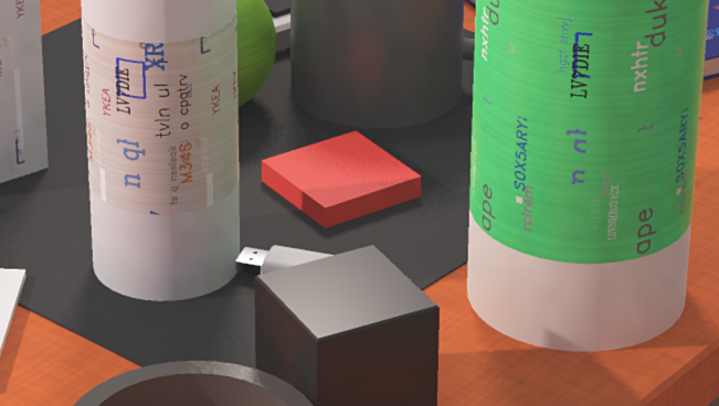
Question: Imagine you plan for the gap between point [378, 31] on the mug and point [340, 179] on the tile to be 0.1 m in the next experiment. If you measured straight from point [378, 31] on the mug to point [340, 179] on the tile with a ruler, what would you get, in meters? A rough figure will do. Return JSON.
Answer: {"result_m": 0.08}

